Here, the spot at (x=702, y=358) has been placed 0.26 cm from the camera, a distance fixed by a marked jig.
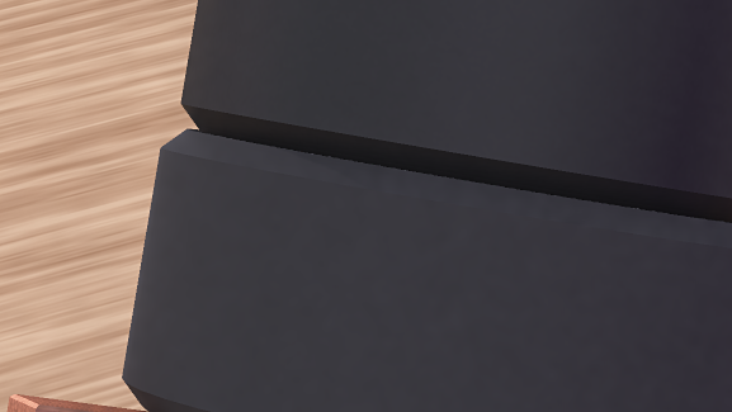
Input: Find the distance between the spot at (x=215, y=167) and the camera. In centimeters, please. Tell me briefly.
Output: Somewhere near 44.7 cm.
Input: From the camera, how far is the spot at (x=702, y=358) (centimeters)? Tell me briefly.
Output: About 44.7 cm, going by the photo. Is 0.26 cm a typo?
